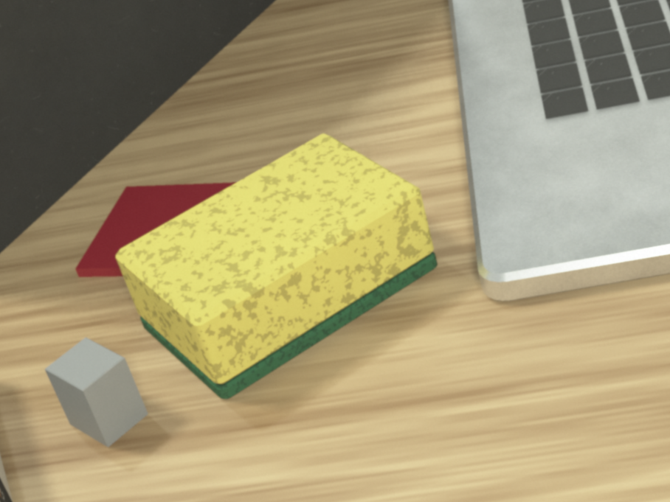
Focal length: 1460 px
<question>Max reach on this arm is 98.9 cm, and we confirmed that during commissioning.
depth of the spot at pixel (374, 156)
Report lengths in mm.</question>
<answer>It's 573 mm away.</answer>
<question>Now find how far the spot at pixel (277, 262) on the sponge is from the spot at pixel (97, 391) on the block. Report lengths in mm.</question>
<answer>Somewhere around 71 mm.</answer>
